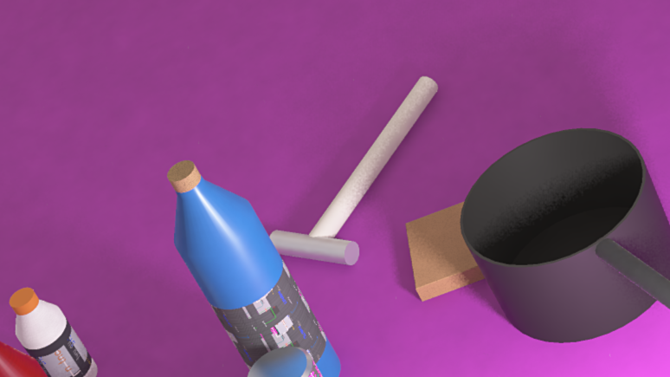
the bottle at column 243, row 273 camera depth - 2.66 meters.
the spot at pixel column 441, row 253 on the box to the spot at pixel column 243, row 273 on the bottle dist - 0.27 meters.
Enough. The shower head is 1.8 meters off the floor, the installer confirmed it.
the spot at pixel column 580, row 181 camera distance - 2.79 meters.
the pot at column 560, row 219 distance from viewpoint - 2.83 meters.
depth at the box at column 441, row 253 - 2.84 meters.
